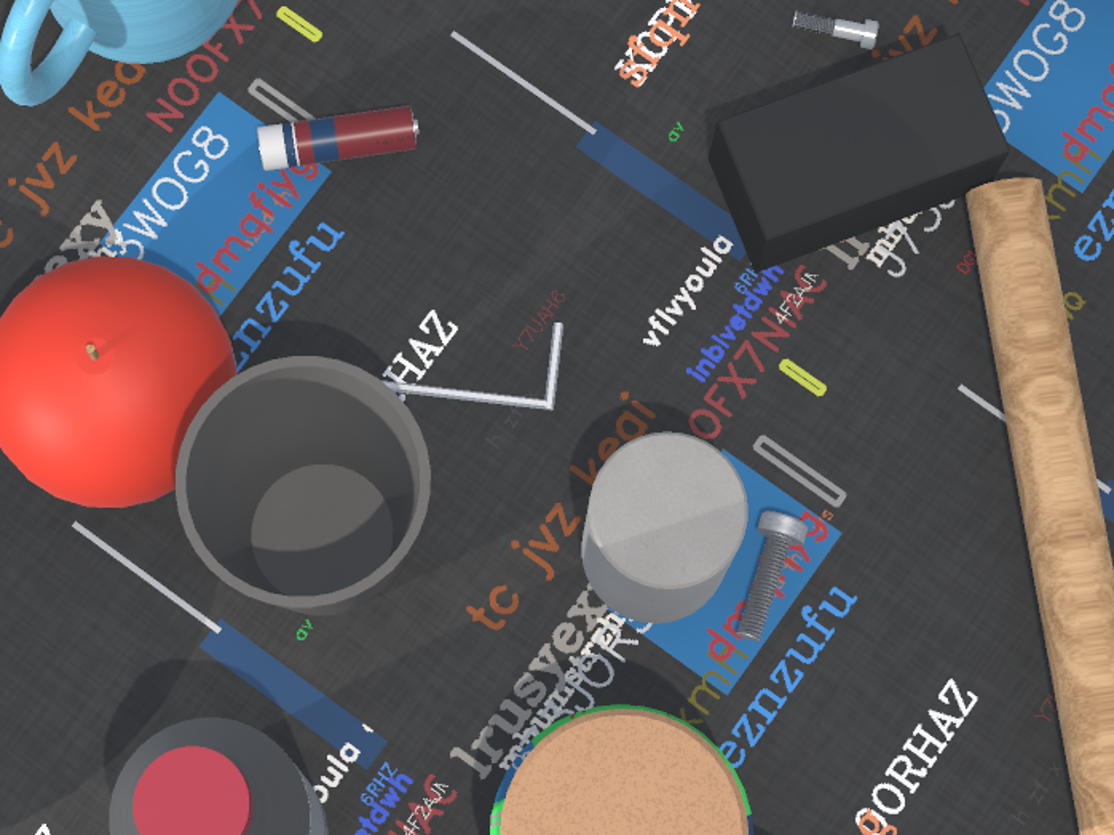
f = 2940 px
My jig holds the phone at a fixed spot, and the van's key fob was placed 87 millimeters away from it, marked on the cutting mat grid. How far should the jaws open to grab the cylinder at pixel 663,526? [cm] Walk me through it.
Depth ≈ 85.1 cm
Edge pixels: (590, 491), (730, 561)
Apparent size = √((730 − 590)² + (561 − 491)²) = 157 px
True size = depth × apparent size / focal length = 85.1 × 157 / 2940 = 4.5 cm
